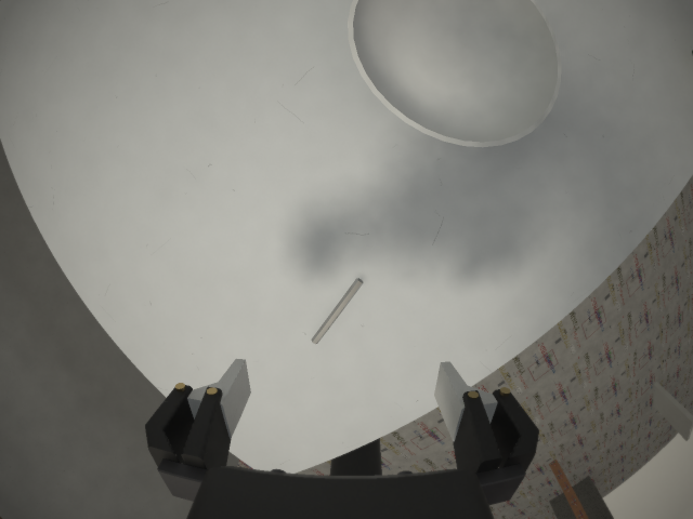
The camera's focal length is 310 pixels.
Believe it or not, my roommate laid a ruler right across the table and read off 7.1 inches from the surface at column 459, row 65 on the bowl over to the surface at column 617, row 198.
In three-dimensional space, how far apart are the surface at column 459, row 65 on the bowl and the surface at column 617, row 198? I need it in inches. 7.1 inches
